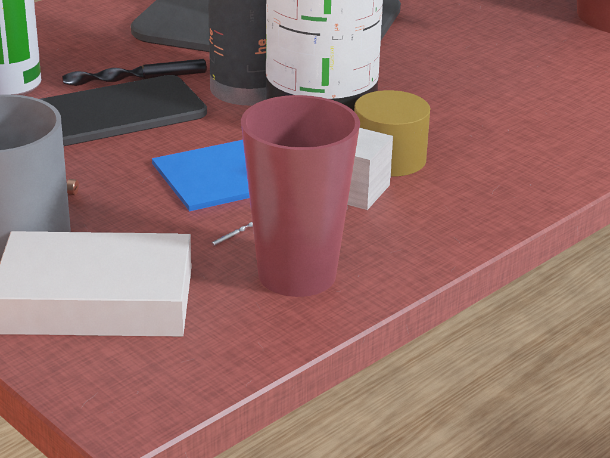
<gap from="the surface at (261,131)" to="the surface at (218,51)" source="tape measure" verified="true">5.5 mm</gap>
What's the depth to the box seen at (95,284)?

about 790 mm

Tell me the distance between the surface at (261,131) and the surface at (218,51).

About 245 mm, going by the photo. Is 5.5 mm a typo?

